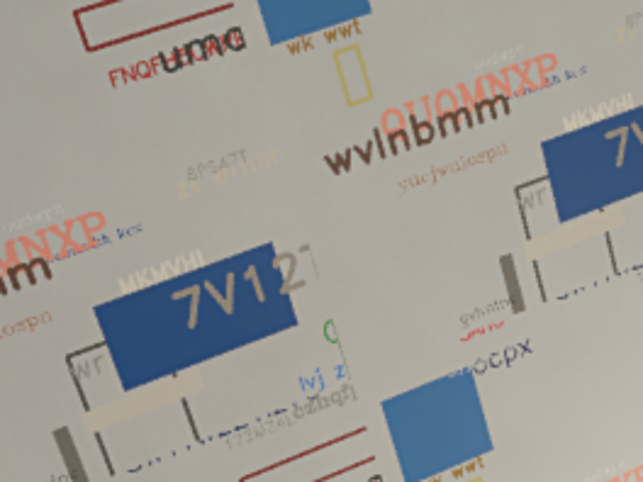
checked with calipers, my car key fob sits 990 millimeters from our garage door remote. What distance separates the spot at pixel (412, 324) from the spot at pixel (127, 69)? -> Around 55 millimeters
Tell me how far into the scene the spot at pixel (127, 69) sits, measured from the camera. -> Around 165 millimeters
